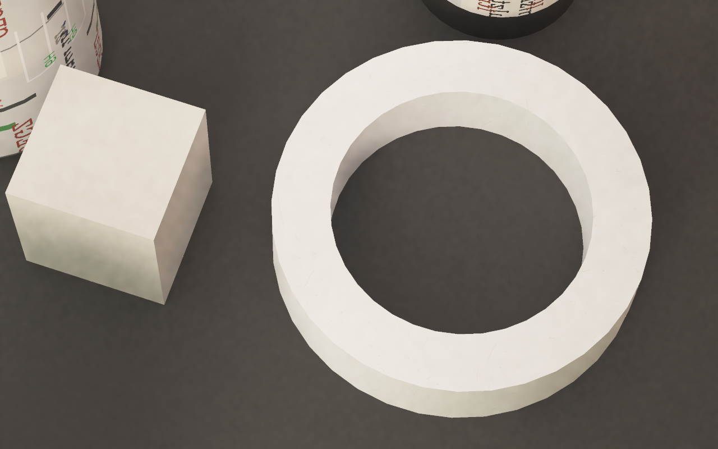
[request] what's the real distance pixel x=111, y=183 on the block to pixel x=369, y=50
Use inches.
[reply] Around 4.4 inches.
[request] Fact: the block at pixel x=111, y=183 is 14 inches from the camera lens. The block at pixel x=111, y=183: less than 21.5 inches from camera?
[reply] Yes.
